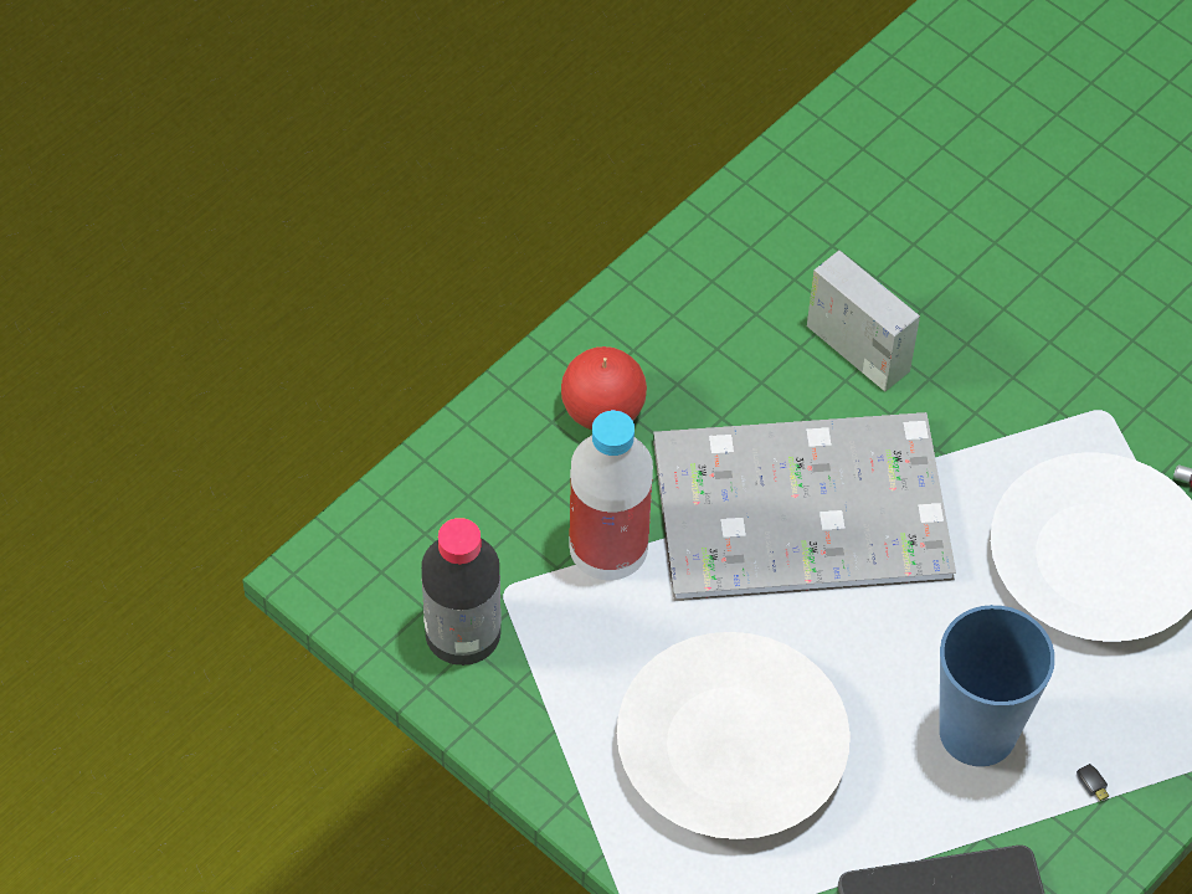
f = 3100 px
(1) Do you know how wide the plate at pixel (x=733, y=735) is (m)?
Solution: about 0.17 metres
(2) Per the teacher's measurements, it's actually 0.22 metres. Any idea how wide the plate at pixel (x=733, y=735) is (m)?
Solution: 0.22 metres
